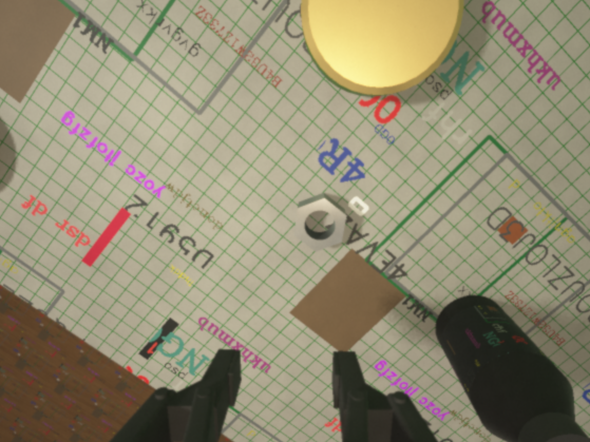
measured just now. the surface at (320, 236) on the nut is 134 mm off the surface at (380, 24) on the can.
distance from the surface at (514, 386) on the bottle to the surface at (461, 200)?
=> Straight line: 120 mm.
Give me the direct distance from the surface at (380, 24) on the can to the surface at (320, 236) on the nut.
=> It comes to 134 mm.
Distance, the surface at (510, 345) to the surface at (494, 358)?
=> Straight line: 14 mm.
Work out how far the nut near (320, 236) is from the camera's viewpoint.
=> The depth is 262 mm.
